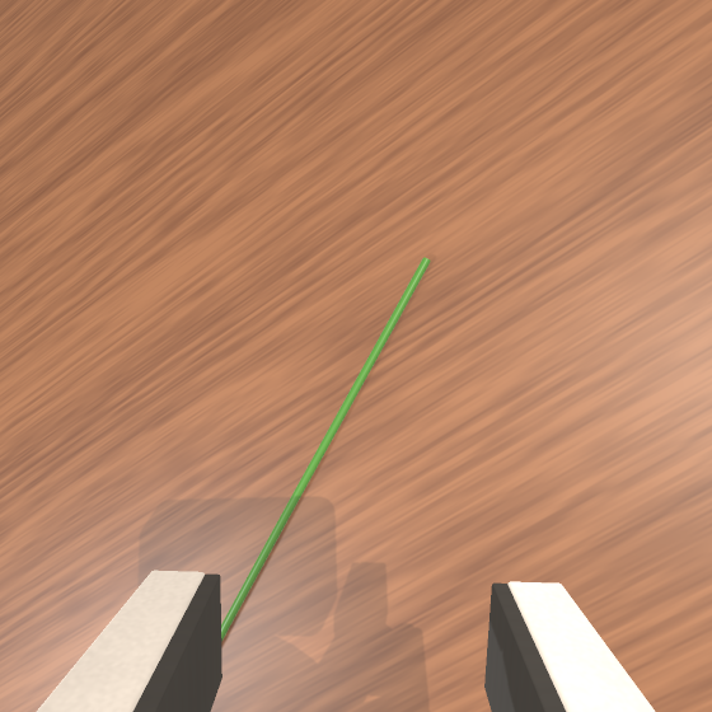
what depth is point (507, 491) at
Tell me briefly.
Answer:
Seen from the camera, point (507, 491) lies at a depth of 17cm.
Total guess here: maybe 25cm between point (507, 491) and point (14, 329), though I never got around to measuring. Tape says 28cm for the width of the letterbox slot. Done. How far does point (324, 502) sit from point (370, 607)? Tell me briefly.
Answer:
The 3D distance between point (370, 607) and point (324, 502) comes to 4cm.
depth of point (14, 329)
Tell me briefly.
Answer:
The distance between the lens and point (14, 329) is 25cm.
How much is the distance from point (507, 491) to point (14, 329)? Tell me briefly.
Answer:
Taking depth into account, point (507, 491) and point (14, 329) are 24cm apart.
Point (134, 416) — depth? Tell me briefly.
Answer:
In camera coordinates, point (134, 416) has a depth of 22cm.
